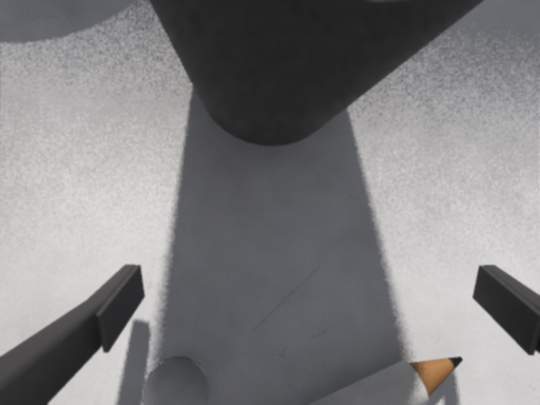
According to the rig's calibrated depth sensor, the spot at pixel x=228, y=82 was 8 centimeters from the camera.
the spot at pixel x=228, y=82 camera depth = 8 centimeters.
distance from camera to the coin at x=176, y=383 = 12 centimeters.
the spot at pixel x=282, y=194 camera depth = 13 centimeters.
